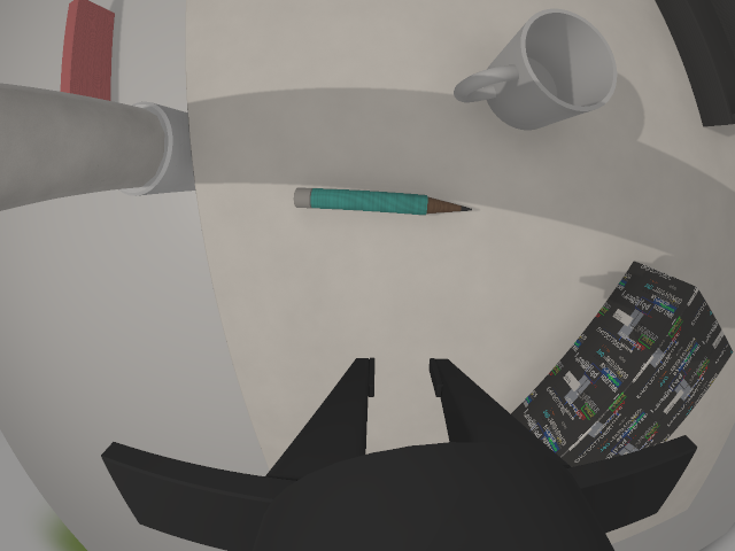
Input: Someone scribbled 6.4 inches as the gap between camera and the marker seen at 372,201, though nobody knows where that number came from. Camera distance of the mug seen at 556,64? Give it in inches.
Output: 8.3 inches
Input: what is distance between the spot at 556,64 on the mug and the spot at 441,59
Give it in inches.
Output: 3.7 inches
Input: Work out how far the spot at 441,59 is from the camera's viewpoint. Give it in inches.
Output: 9.4 inches
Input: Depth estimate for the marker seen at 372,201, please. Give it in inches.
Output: 10.1 inches
